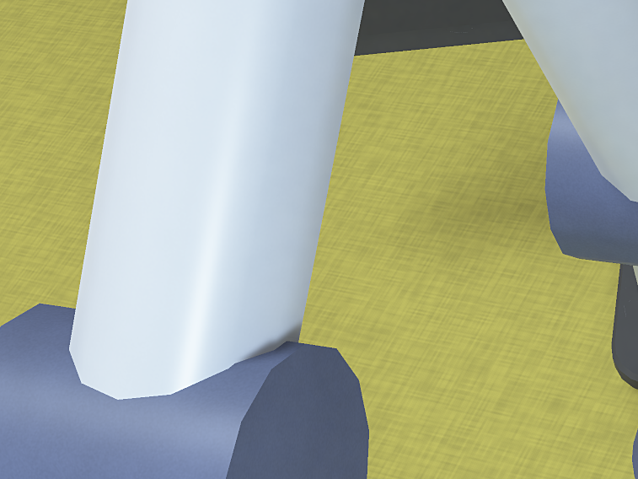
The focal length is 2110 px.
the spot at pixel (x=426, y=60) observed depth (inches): 44.6
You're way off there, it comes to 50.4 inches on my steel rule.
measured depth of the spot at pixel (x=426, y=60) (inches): 50.4
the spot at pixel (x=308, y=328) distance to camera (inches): 45
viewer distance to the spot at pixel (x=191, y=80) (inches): 21.8
